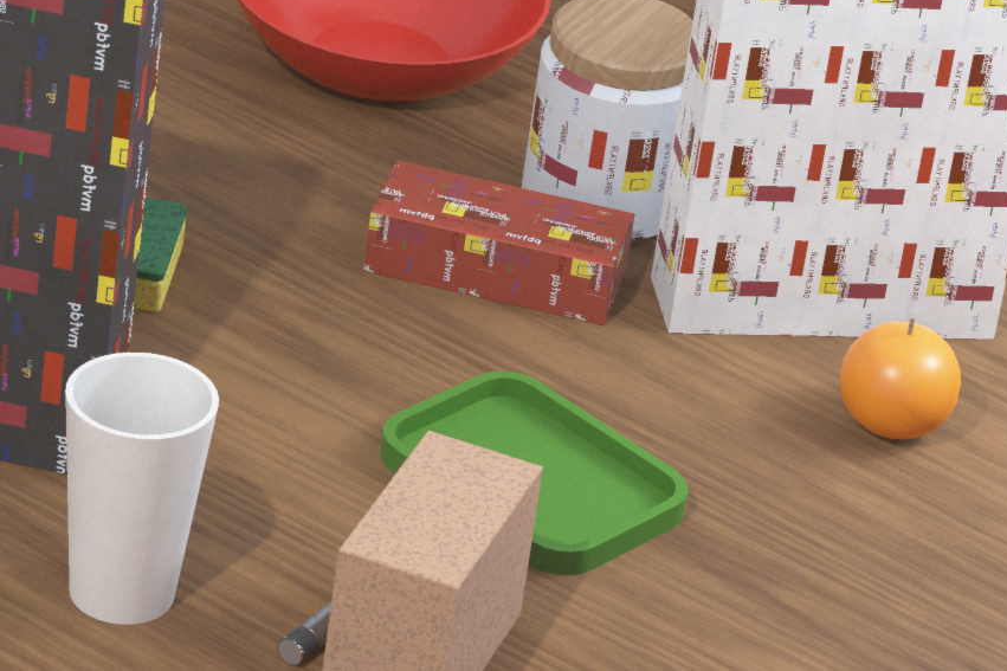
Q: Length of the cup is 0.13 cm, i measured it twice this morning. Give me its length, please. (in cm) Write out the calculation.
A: 0.13 cm can't be right, so I'll go by the picture.
Distance ≈ 231.6 cm
Opposite edges: (142, 353), (142, 621)
Apparent size = 621 − 353 = 268 px
Focal length ≈ 4970 px
Physical size = distance × apparent size / focal length = 231.6 × 268 / 4970 = 12.5 cm
